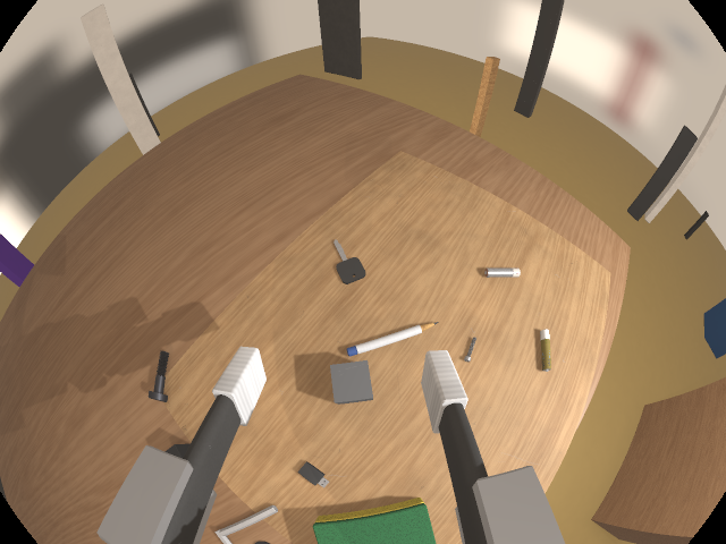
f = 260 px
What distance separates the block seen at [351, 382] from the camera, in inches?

7.8

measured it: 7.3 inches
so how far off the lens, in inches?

7.3

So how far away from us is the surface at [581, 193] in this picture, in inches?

48.6

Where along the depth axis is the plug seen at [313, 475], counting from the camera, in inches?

6.5

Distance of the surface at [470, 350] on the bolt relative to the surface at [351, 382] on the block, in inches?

4.4

